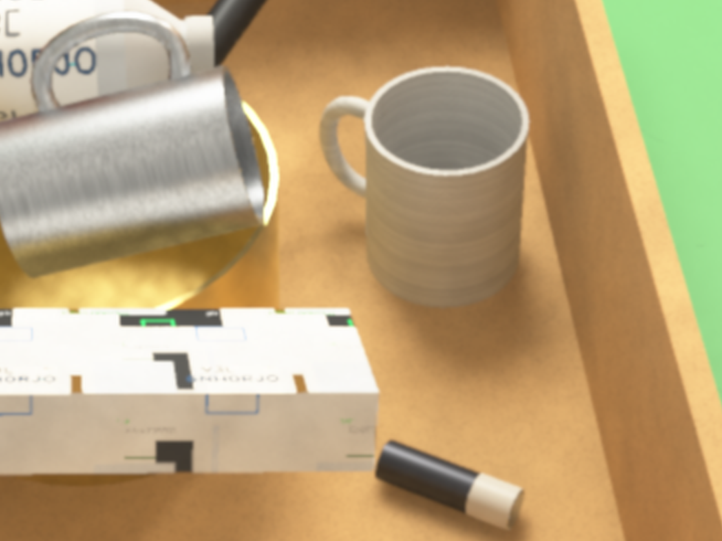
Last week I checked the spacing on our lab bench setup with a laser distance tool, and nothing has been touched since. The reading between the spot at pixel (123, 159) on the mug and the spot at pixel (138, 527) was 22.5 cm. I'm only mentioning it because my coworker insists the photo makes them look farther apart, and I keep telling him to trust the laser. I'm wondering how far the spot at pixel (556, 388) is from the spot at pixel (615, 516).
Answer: 10.2 cm
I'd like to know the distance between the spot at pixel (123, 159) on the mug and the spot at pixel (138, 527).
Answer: 22.5 cm
